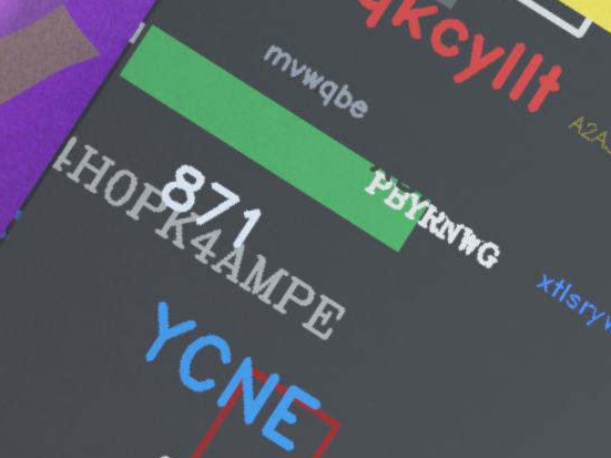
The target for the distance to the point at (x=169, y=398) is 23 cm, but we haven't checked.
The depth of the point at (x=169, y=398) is 62.7 cm.
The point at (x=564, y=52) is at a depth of 63.3 cm.
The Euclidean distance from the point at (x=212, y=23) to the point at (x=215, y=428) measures 7.1 cm.
